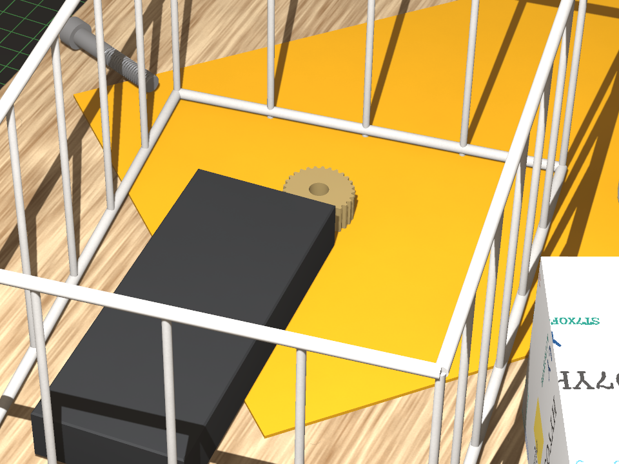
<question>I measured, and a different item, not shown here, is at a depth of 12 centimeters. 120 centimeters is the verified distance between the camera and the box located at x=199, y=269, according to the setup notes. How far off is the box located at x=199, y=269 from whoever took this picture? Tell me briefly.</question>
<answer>The depth is 120 centimeters.</answer>
